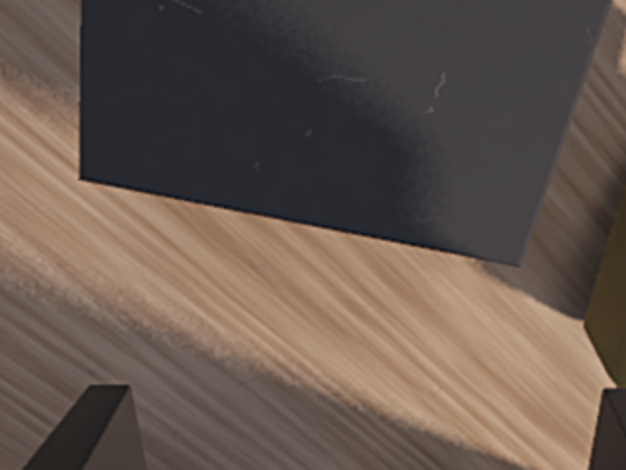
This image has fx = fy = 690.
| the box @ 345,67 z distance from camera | 0.086 m. |
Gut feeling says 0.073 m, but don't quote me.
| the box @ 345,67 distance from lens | 0.086 m. |
